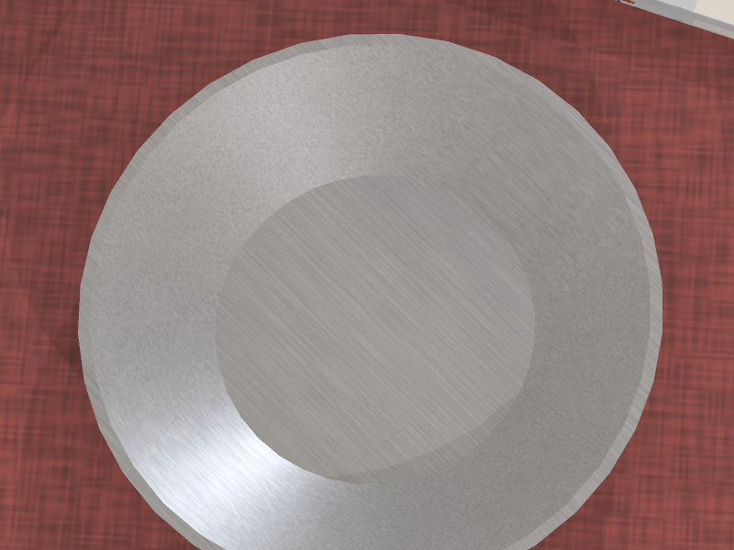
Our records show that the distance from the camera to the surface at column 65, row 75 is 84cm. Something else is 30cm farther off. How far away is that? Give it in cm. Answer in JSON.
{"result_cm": 114}
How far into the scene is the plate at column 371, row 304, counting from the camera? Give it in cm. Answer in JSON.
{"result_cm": 81.1}
